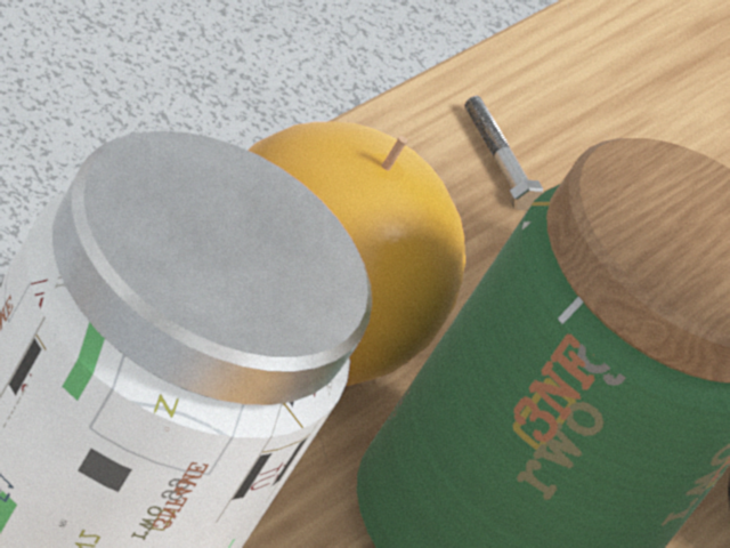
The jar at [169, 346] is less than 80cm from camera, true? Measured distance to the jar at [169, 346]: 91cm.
no
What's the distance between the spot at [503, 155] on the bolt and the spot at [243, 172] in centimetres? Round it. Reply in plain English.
36cm
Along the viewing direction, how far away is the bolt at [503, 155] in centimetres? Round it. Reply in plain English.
132cm.
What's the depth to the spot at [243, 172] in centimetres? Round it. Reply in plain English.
The depth is 97cm.
